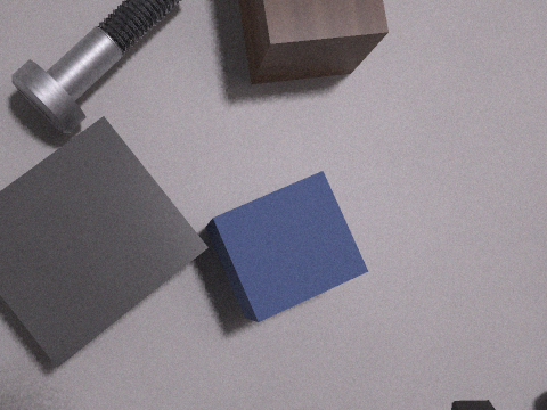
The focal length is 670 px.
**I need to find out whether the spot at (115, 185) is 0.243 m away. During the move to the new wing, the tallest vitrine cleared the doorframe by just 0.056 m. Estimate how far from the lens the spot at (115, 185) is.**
I'd estimate 0.183 m.

